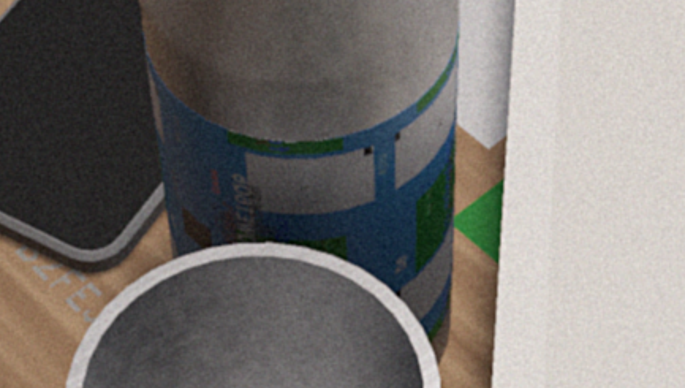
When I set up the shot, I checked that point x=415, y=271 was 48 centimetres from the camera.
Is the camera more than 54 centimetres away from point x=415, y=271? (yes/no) No
